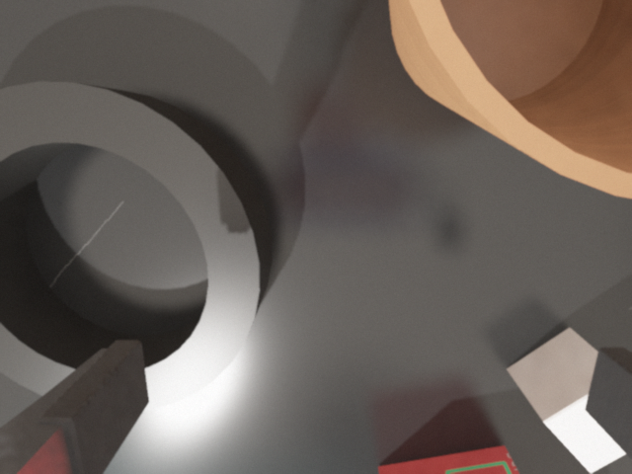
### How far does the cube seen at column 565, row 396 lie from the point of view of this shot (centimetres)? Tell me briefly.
About 12.1 cm.

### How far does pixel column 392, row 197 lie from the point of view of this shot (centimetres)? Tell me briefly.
Depth: 12.9 cm.

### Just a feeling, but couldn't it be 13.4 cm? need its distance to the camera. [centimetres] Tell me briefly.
Maybe 12.9 cm.

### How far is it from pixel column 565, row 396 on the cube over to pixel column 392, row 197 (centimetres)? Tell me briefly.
About 8.5 cm apart.

